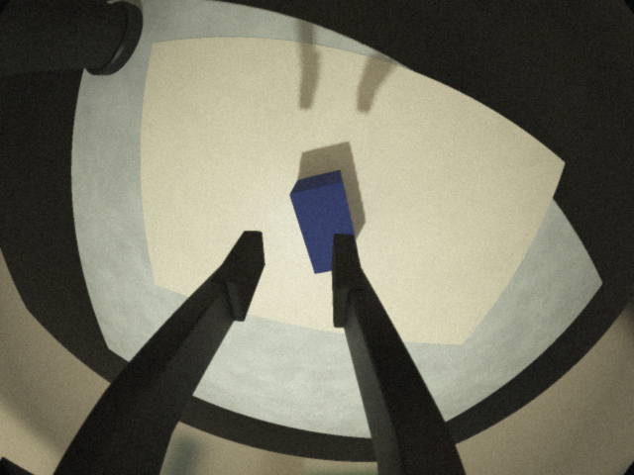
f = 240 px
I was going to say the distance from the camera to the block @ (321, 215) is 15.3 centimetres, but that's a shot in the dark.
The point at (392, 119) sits 17.9 centimetres from the camera.
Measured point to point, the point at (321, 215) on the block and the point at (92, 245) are 37.2 centimetres apart.
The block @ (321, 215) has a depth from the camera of 17.6 centimetres.
